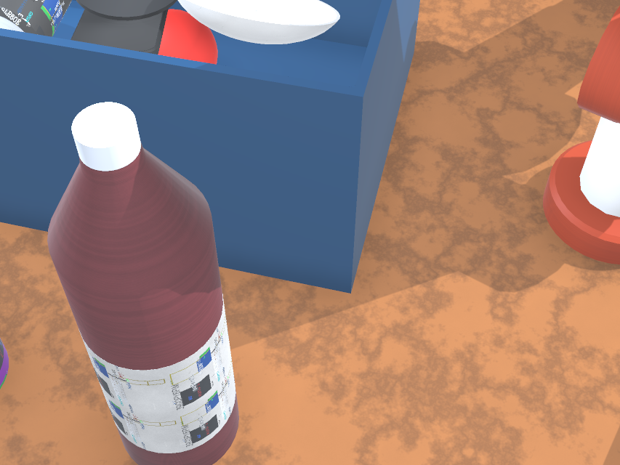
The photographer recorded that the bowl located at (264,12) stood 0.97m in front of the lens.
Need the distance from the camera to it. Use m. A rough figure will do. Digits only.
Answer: 0.97
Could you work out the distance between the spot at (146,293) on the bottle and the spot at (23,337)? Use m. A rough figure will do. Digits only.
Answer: 0.33
